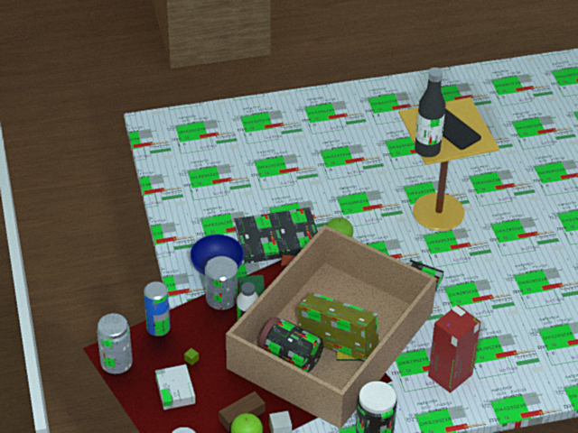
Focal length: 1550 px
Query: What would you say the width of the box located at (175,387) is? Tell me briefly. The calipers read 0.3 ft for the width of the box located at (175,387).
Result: 0.3 ft wide.
